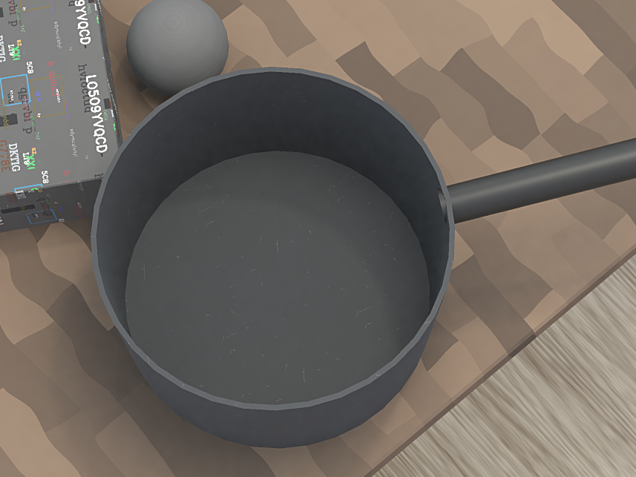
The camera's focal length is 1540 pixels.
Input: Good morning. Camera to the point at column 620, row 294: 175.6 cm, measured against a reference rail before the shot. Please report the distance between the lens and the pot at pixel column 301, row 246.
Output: 95.9 cm
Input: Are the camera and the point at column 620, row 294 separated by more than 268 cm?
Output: no
